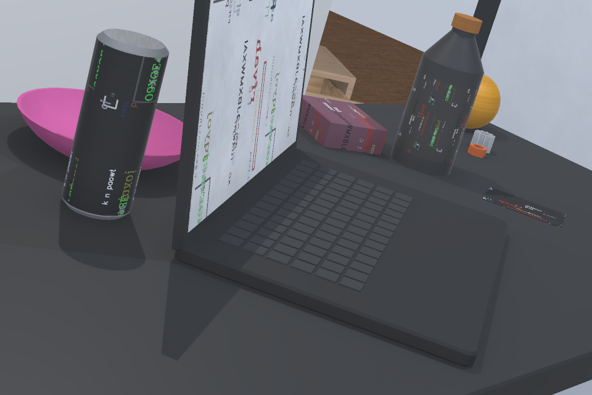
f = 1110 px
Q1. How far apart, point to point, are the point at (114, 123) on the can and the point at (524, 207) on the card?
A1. 0.529 m.

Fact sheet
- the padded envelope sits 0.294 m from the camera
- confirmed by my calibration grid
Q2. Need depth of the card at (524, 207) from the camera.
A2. 1.168 m.

